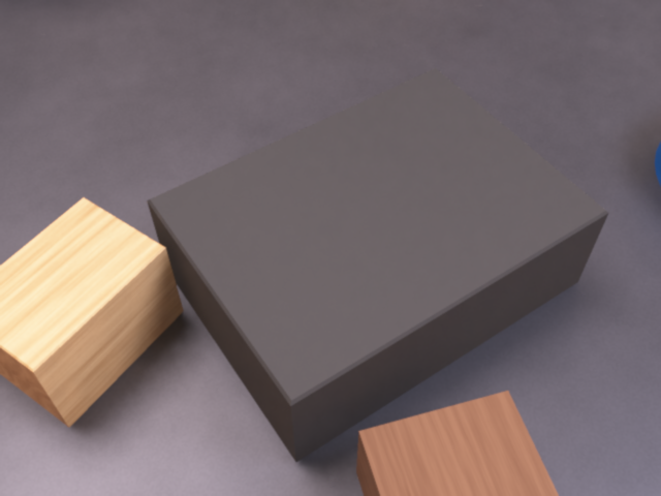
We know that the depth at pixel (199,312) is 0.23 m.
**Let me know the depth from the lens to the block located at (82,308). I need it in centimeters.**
19.9

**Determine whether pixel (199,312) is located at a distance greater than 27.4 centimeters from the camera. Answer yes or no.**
no

